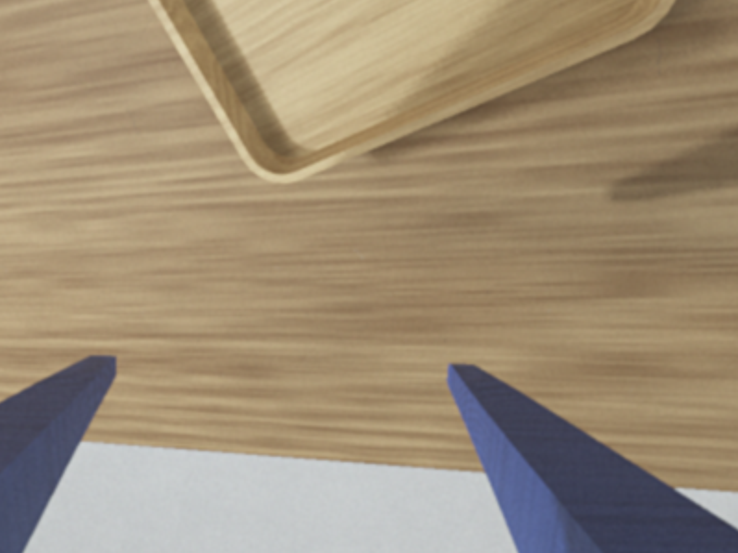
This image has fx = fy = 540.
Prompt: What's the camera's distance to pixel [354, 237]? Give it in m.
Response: 0.217

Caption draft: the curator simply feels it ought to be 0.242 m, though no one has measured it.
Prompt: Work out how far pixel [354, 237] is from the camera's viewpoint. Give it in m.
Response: 0.217

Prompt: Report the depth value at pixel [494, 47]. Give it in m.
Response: 0.168

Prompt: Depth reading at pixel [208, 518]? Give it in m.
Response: 1.684

